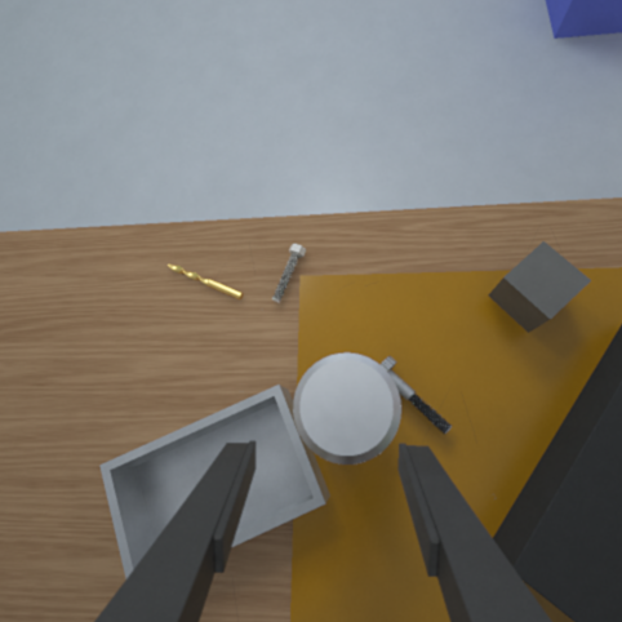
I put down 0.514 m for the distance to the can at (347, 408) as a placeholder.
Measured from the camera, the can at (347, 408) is 0.204 m away.
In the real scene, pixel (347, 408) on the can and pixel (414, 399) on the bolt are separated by 0.127 m, point to point.
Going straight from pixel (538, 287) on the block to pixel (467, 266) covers 0.068 m.
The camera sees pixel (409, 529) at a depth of 0.305 m.
